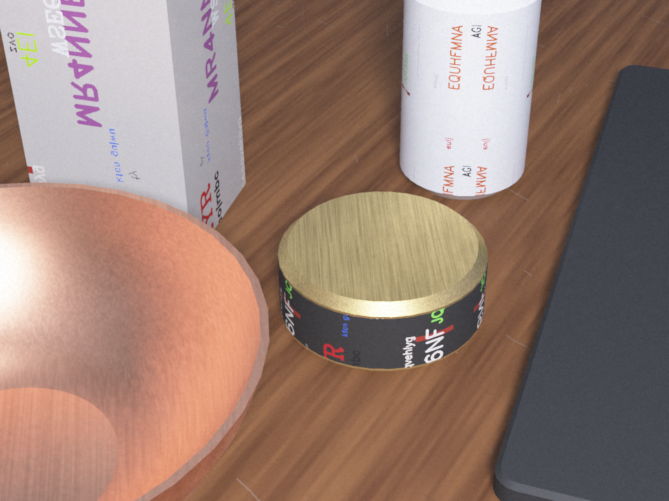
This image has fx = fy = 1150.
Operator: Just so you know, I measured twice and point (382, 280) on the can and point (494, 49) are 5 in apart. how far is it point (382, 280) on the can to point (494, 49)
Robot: 5 in
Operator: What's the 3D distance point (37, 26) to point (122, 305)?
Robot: Approximately 4.7 in
